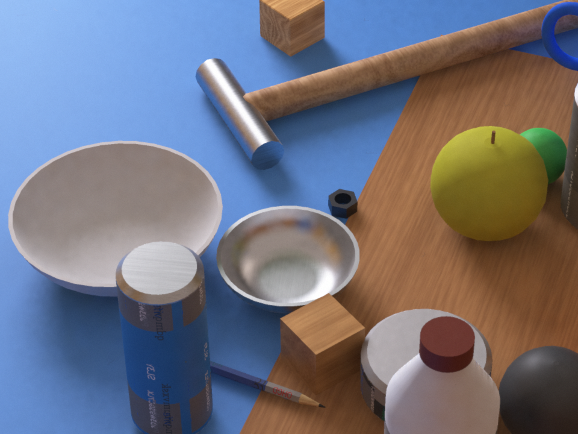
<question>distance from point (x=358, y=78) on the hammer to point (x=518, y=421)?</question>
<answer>0.374 m</answer>
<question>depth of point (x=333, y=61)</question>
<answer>1.392 m</answer>
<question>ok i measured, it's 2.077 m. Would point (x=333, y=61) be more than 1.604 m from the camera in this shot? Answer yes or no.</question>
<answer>yes</answer>
